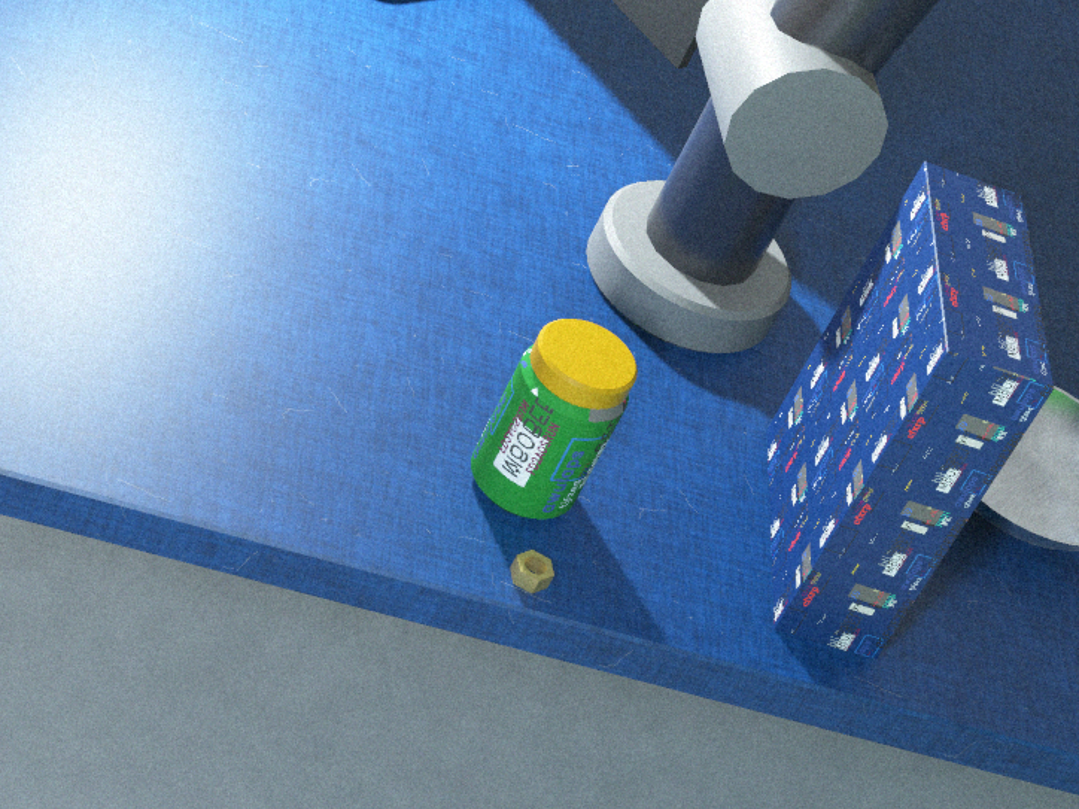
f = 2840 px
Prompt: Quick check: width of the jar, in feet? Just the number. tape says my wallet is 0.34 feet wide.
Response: 0.2

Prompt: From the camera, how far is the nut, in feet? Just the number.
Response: 4.9

